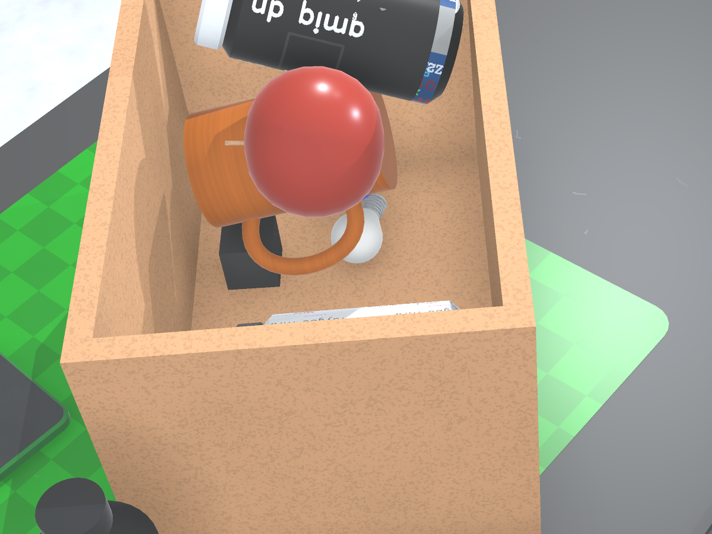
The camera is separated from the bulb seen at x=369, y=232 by 33 inches.
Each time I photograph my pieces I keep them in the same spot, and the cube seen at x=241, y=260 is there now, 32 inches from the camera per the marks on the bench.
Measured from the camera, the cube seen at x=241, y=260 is 32 inches away.
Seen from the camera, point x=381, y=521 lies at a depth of 27 inches.
